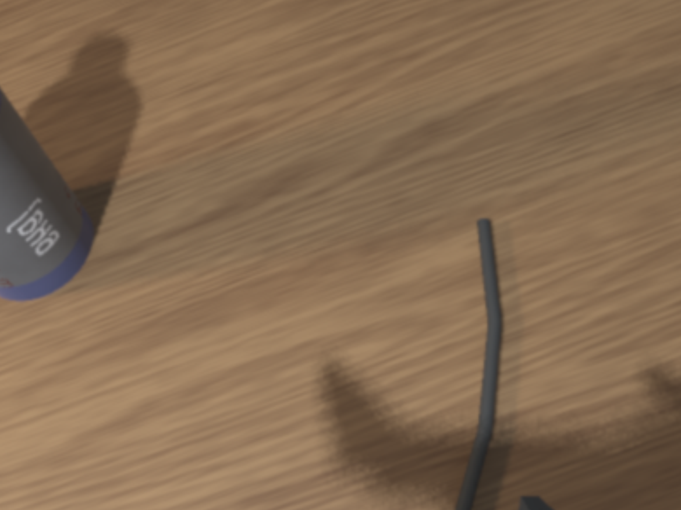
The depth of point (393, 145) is 0.393 m.
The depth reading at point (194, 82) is 0.435 m.
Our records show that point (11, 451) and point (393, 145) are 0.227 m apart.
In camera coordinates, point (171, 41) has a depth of 0.43 m.
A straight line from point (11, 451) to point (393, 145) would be 0.227 m long.
